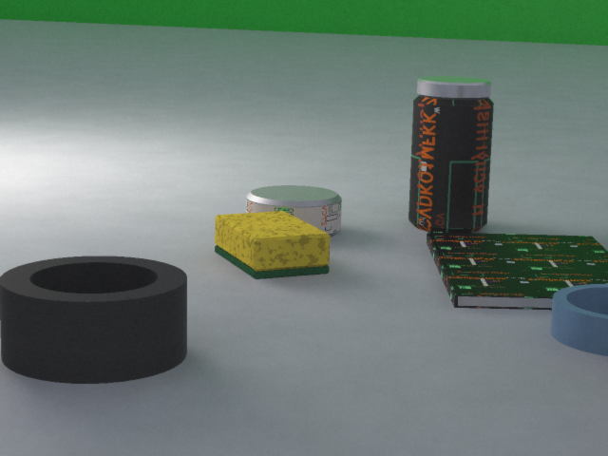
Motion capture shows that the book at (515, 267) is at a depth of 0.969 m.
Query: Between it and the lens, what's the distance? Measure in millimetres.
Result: 969
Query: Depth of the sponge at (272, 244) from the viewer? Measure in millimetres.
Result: 949
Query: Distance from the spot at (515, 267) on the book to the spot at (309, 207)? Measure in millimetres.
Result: 197
